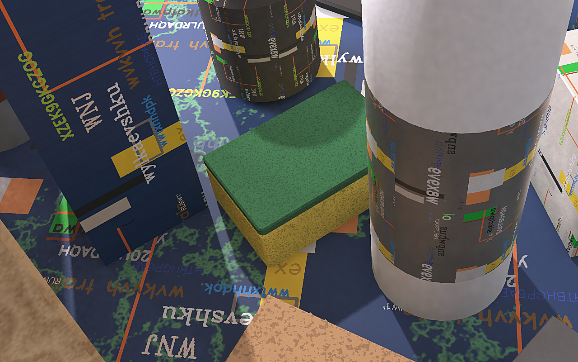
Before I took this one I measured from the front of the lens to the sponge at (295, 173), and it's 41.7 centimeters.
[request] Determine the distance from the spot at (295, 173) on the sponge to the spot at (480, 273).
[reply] 12 centimeters
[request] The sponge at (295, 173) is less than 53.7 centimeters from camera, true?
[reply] yes
